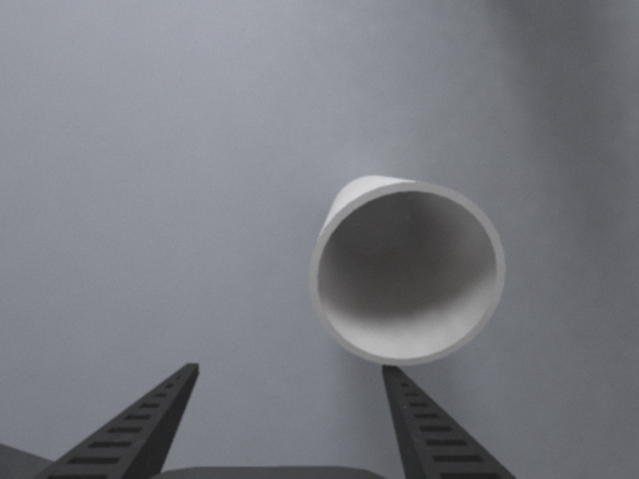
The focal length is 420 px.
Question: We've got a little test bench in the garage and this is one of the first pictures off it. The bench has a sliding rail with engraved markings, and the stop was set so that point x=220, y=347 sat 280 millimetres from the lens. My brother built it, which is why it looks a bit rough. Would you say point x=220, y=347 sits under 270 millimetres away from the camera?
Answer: no

